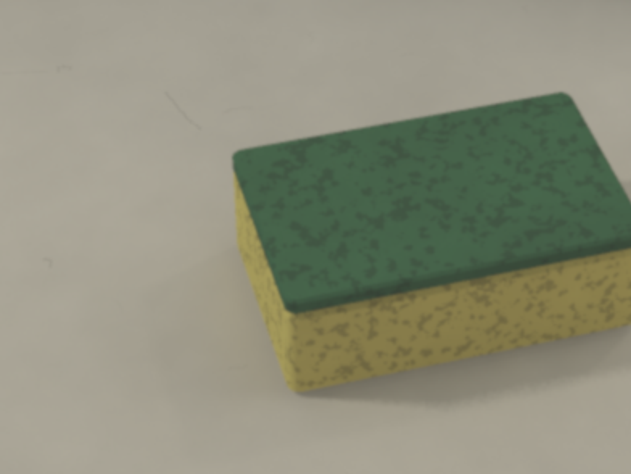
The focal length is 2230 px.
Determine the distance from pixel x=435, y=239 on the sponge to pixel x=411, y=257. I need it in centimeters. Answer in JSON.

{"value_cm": 1.1}

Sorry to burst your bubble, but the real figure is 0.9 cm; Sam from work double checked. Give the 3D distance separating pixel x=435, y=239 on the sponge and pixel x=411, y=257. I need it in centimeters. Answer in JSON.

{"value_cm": 0.9}

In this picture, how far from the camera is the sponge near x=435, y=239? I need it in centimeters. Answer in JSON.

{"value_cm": 55.7}

